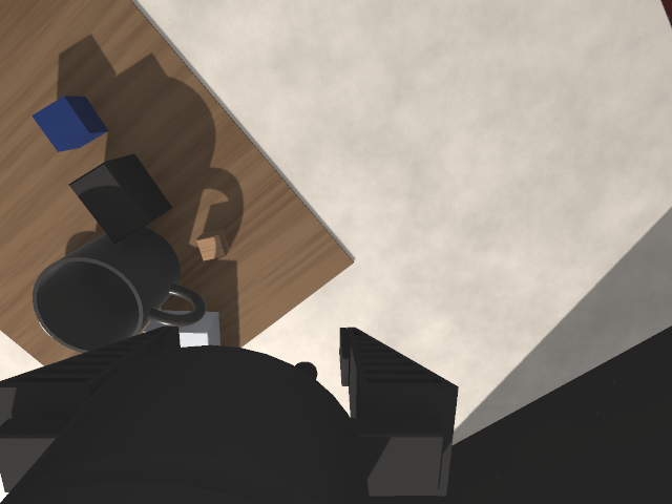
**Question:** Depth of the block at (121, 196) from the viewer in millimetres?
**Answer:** Roughly 317 mm

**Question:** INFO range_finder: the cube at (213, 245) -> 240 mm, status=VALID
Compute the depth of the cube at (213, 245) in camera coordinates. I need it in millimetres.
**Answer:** 240 mm

